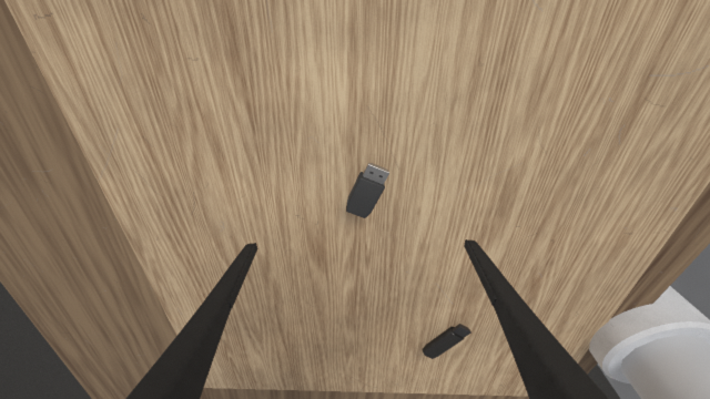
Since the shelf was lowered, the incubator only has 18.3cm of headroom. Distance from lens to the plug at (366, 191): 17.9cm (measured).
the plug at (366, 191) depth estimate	17.9cm
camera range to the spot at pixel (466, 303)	24.5cm
